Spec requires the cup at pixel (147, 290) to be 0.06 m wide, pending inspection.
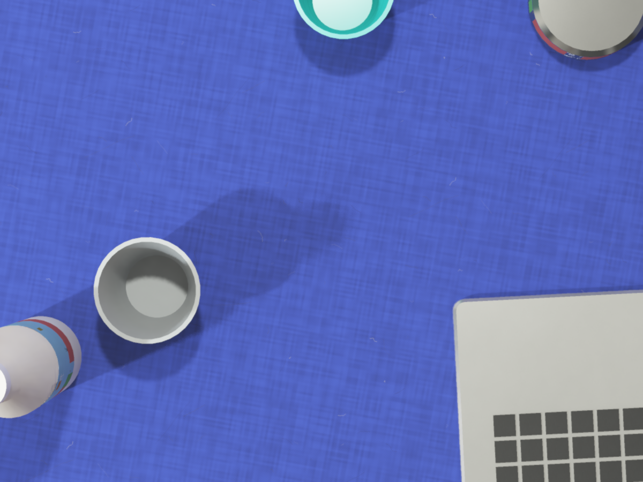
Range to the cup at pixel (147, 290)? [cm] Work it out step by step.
Real size ~ 7.4 cm
Endpoints: (109, 253), (184, 328)
Apparent size = sqrt((184 - 109)**2 + (328 - 253)**2) = 106 px
Focal length ~ 1790 px
Distance = focal length * real size / apparent size = 1790 * 7.4 / 106 = 125.0 cm
